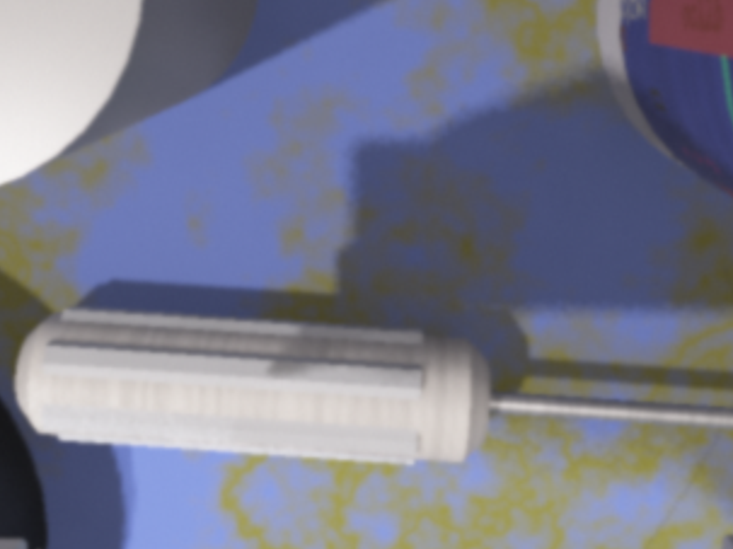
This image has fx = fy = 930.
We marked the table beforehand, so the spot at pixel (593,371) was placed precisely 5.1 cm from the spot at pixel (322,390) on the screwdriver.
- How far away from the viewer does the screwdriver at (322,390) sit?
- 14.9 cm
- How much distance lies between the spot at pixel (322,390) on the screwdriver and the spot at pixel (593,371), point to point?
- 5.1 cm
